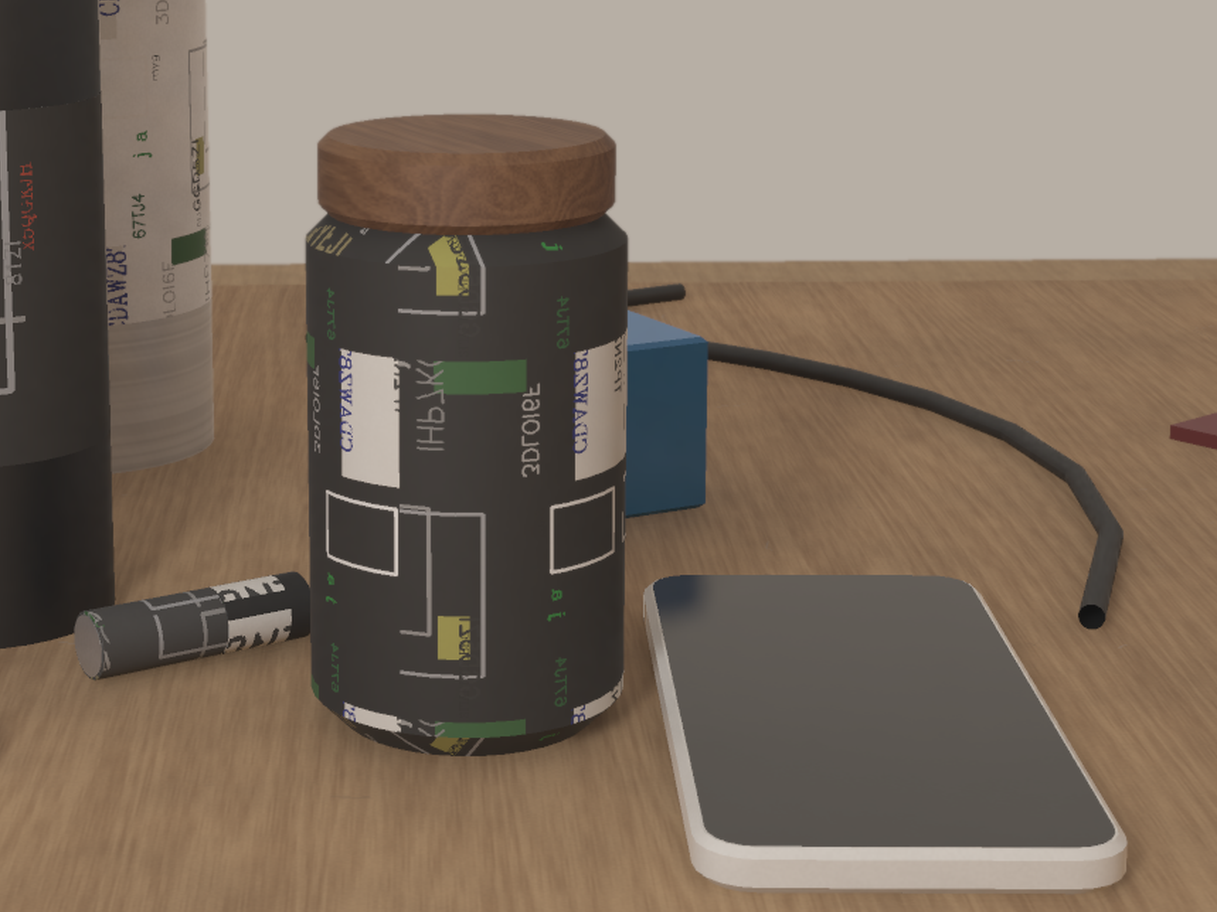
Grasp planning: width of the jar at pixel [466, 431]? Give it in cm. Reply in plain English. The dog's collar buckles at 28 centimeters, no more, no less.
That'd be about 6 centimeters.
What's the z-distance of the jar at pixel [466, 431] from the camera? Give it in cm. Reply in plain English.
Roughly 48.6 centimeters from the viewpoint.
